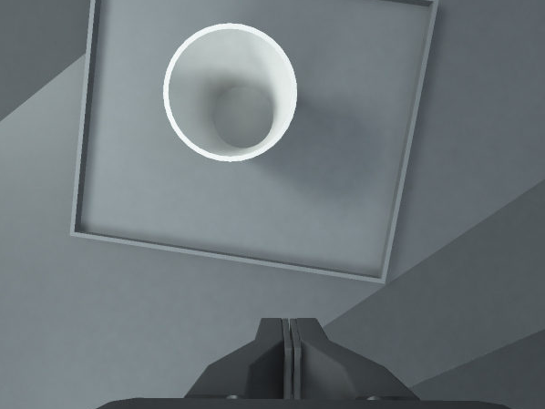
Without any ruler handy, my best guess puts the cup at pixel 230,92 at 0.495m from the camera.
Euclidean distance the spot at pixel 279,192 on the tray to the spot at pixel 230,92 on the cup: 0.093m
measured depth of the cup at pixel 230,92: 0.264m
